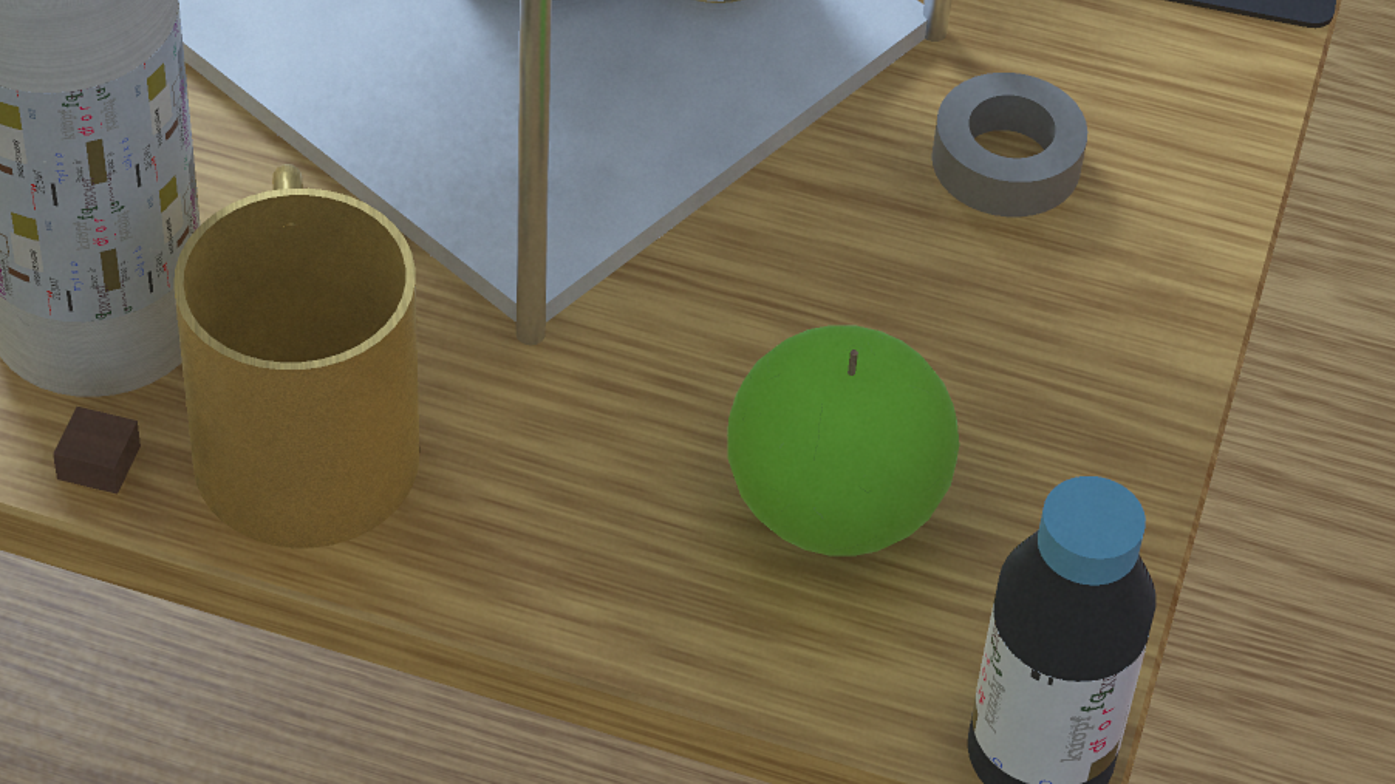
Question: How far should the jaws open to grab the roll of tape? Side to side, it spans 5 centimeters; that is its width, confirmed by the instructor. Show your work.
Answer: Real size ≈ 5.0 cm (your figure)
No estimate is needed, so the answer is 5.0 cm.
